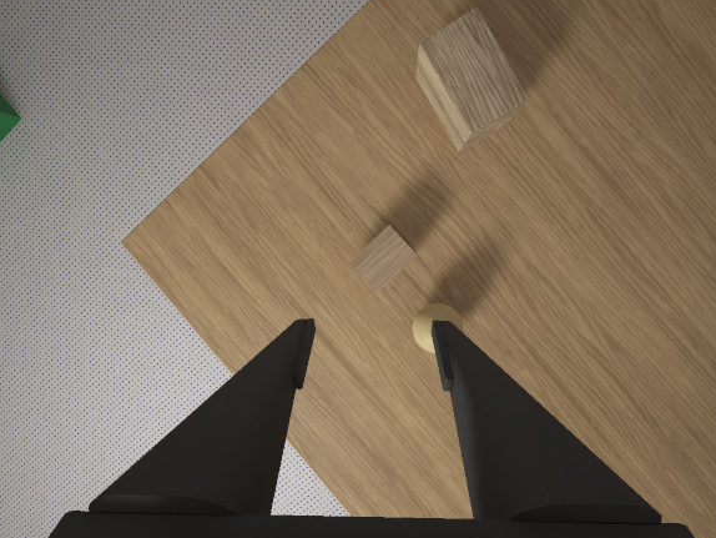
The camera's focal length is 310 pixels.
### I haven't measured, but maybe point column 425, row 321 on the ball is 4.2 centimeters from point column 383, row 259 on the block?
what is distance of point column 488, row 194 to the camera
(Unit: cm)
27.2

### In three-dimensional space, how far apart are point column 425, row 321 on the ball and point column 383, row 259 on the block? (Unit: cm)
6.2

